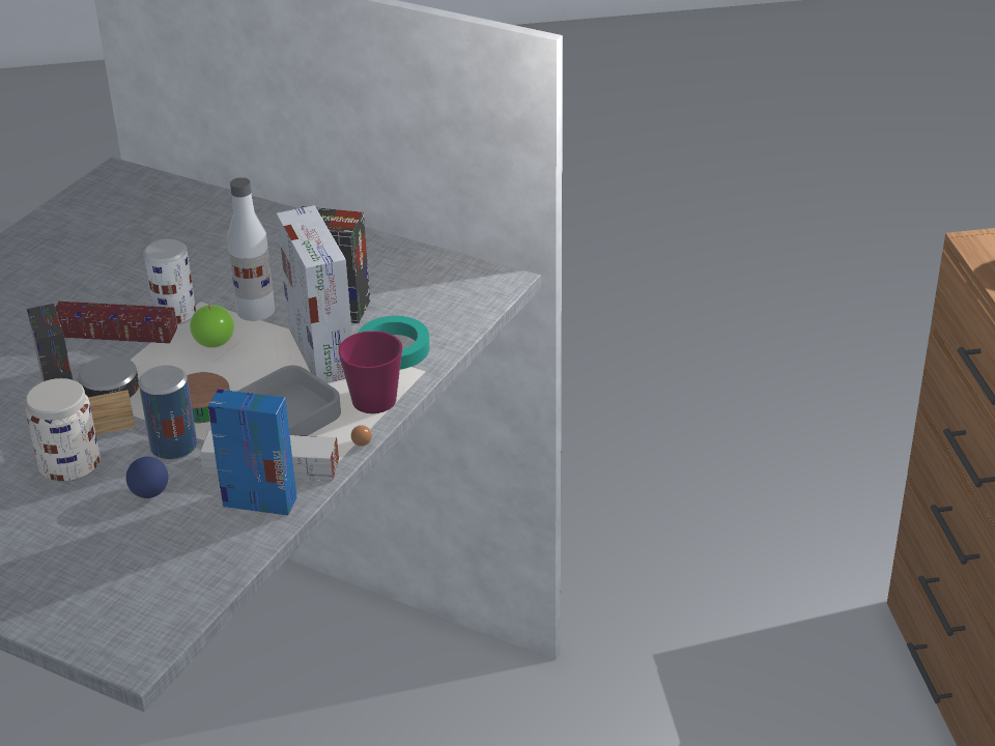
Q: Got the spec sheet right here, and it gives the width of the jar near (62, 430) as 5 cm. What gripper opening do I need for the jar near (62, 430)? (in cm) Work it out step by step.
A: Real span = 5.0 cm (your figure)
Answer: 5.0 cm
